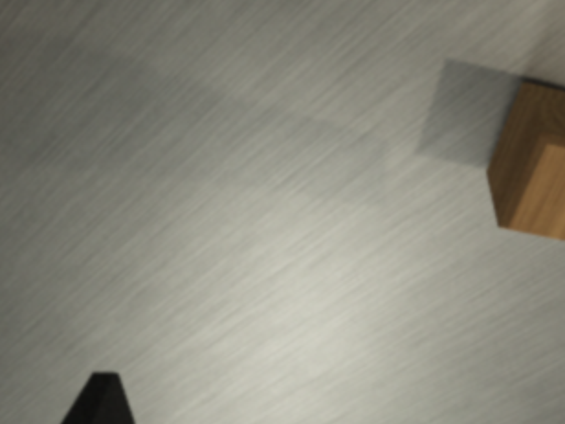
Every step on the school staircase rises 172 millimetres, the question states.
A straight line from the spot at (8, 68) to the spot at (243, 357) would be 101 millimetres long.
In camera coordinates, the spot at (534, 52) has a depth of 132 millimetres.
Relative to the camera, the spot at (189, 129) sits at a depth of 155 millimetres.
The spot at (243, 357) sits 201 millimetres from the camera.
